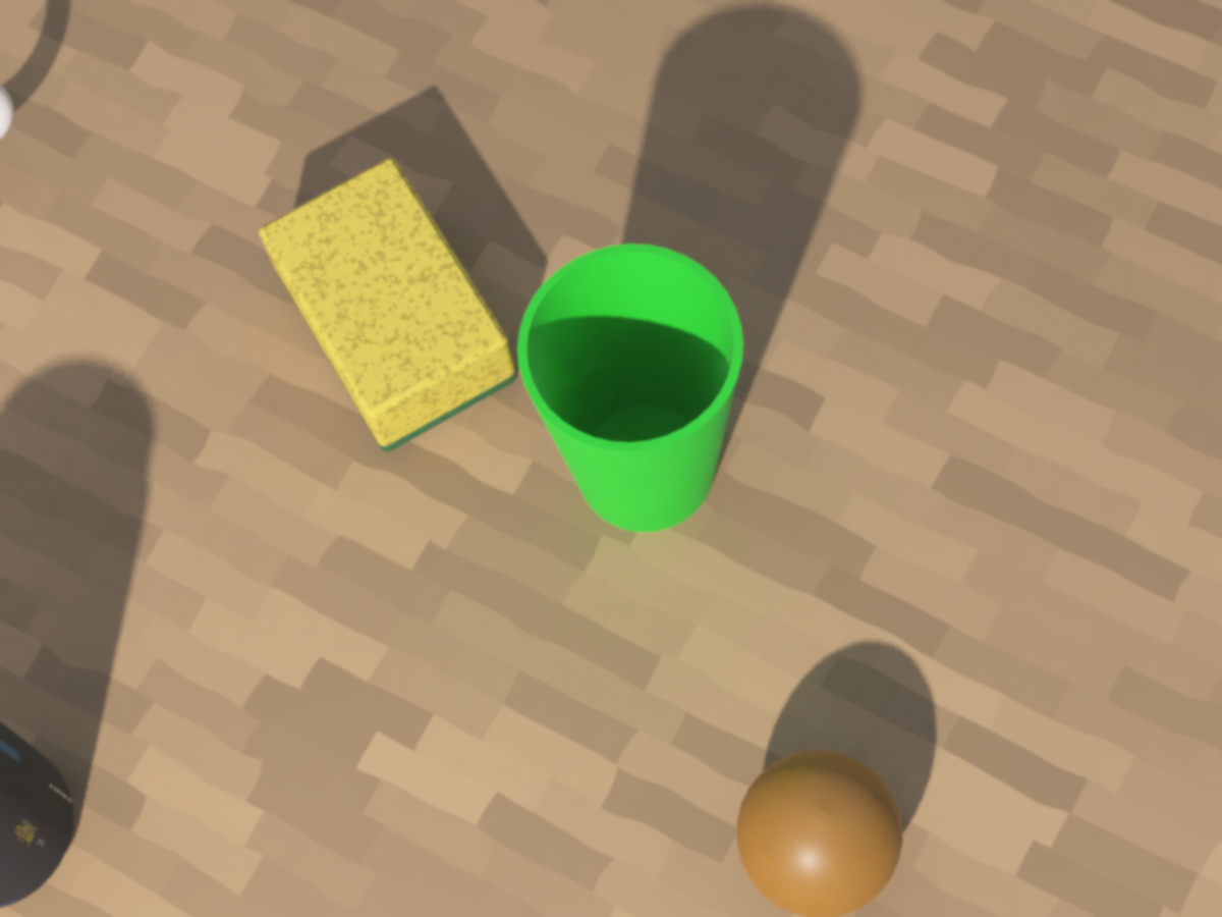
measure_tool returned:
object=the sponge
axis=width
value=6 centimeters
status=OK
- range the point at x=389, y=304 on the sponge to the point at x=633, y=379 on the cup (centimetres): 9
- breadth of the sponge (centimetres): 6
